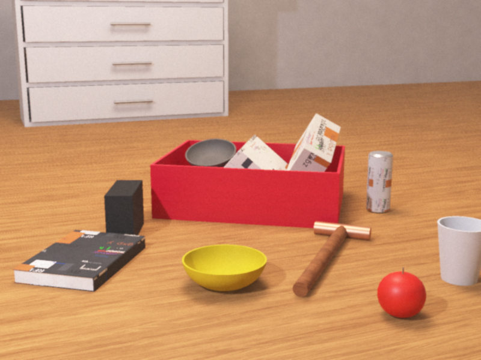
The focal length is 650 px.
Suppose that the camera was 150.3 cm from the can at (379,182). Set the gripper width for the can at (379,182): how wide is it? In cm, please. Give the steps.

Depth = 150.3 cm (as stated)
Endpoints: (367, 181), (391, 183)
Apparent span = sqrt((391 - 367)**2 + (183 - 181)**2) = 24 px
True span = depth * apparent span / focal length = 150.3 * 24 / 650 = 5.5 cm
